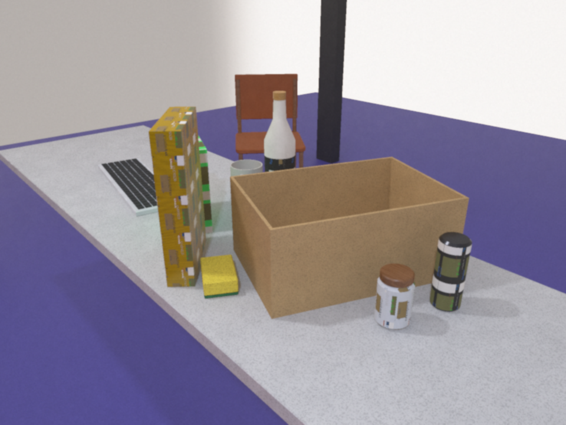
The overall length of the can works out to 139 millimeters.
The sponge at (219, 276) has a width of 61 millimeters.
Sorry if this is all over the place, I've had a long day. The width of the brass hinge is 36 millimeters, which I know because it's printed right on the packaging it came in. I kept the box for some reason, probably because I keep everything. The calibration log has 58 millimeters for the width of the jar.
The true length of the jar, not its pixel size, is 107 millimeters.
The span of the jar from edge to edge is 58 millimeters.
